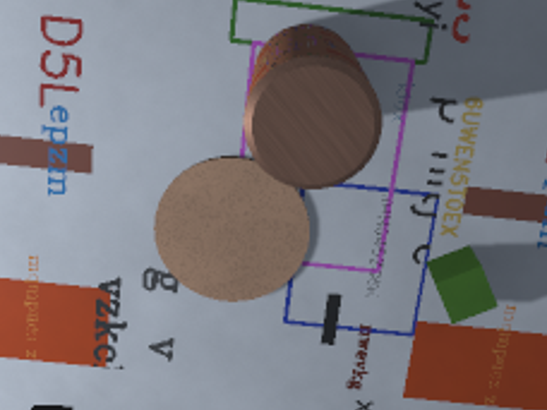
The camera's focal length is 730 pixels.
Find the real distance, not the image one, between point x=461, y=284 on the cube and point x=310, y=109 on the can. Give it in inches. 7.6 inches.
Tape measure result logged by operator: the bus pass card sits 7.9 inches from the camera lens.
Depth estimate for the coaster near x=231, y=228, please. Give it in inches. 19.2 inches.
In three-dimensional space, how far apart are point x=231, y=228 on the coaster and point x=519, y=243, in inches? 7.6 inches.
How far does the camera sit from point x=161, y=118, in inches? 18.3 inches.
